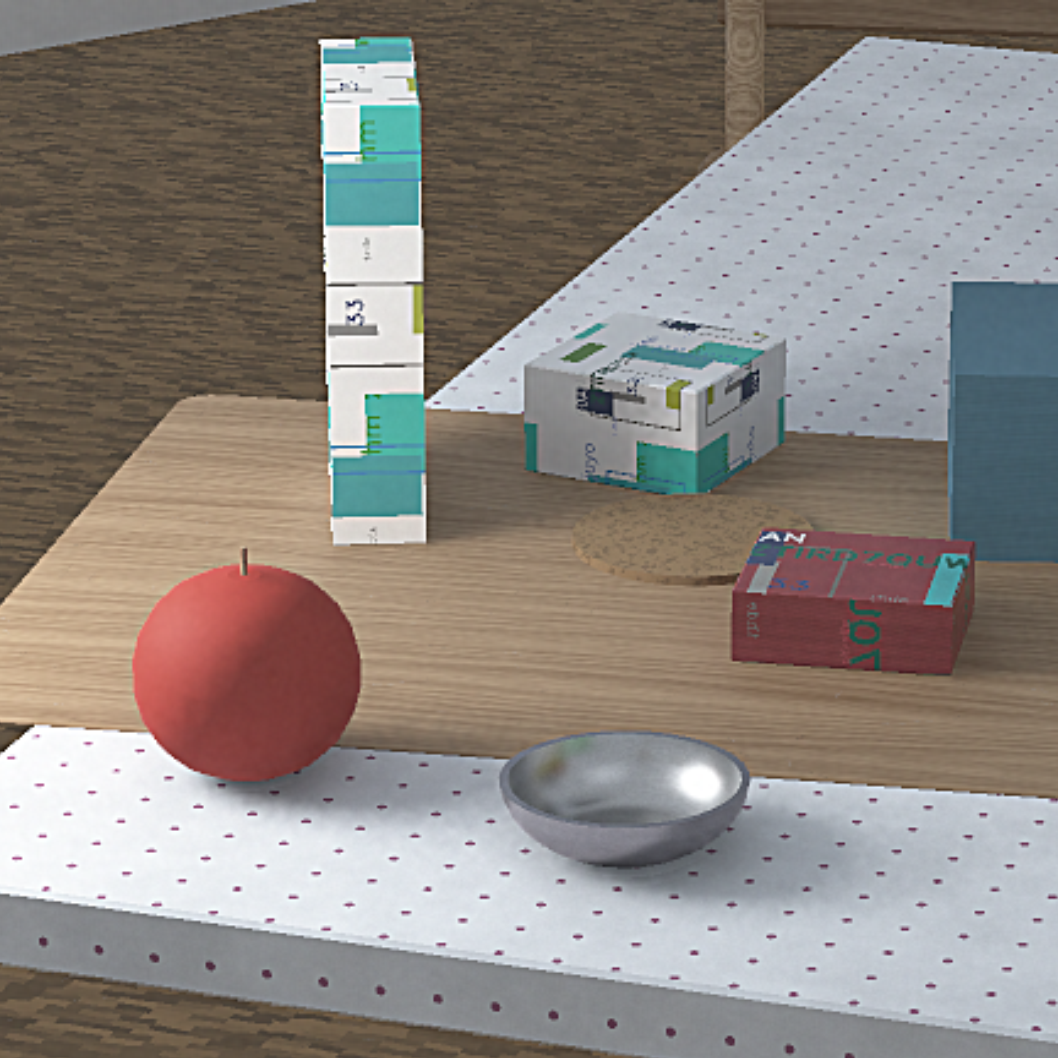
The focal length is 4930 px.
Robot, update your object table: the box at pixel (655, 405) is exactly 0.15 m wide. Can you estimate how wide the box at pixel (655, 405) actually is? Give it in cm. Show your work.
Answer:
Actual size ≈ 15.0 cm (your figure)
So the width is 15.0 cm.
